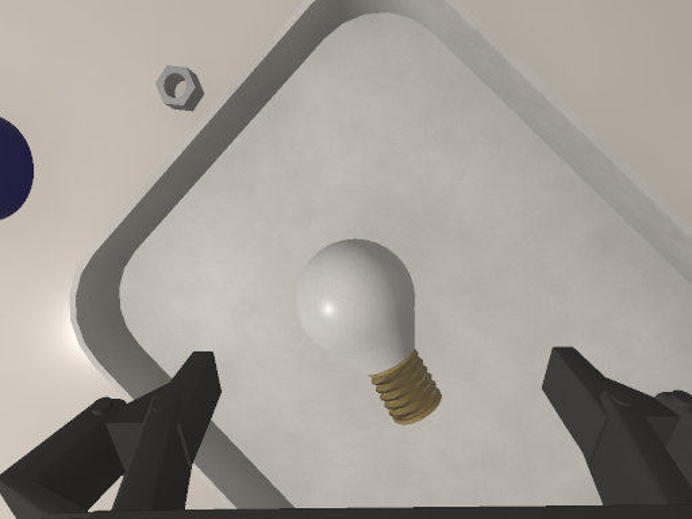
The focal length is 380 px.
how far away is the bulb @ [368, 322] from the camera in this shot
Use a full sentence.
The z-distance from the camera to the bulb @ [368, 322] is 0.15 metres.
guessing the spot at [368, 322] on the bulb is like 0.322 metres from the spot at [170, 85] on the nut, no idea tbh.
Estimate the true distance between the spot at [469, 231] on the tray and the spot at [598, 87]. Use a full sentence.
Measured point to point, the spot at [469, 231] on the tray and the spot at [598, 87] are 0.091 metres apart.
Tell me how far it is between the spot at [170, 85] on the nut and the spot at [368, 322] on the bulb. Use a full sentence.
The distance from the spot at [170, 85] on the nut to the spot at [368, 322] on the bulb is 0.165 metres.
